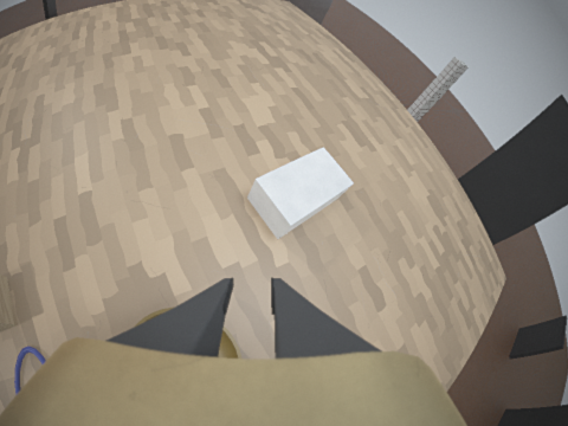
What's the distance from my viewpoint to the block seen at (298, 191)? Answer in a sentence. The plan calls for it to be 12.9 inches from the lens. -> The block seen at (298, 191) sits 10.1 inches from the camera.
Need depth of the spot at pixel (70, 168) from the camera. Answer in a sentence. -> Along the camera's viewing axis, the spot at pixel (70, 168) is 8.3 inches out.
